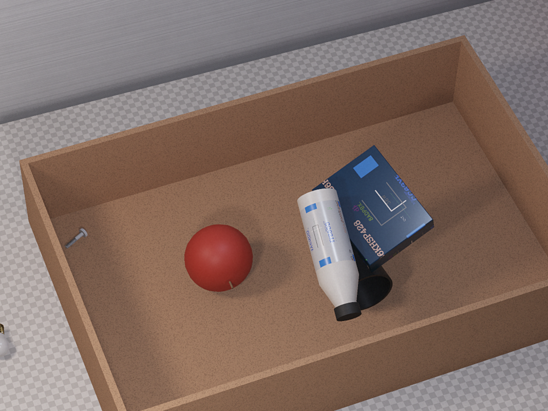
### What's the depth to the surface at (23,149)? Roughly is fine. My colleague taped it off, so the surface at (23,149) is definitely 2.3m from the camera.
2.3m

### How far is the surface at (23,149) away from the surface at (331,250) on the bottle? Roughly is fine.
0.5m

